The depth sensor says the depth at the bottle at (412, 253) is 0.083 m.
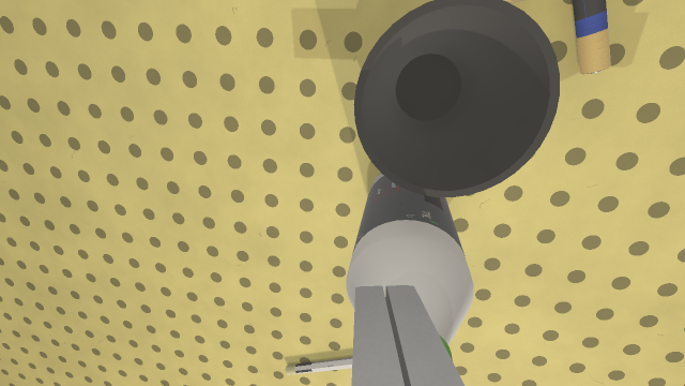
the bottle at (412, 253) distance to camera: 0.083 m
